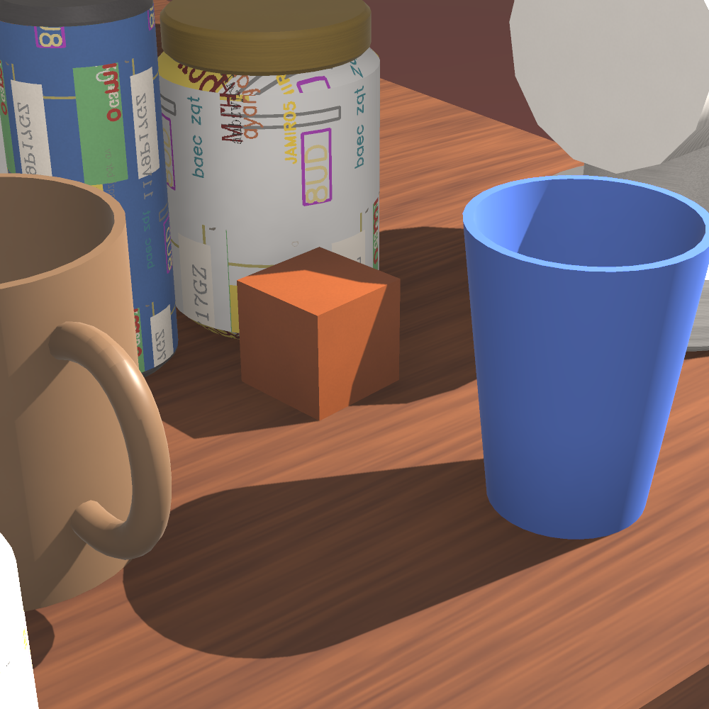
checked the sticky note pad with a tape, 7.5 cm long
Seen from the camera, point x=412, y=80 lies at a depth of 361.3 cm.
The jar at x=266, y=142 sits 46.7 cm from the camera.
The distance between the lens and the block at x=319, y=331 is 44.4 cm.
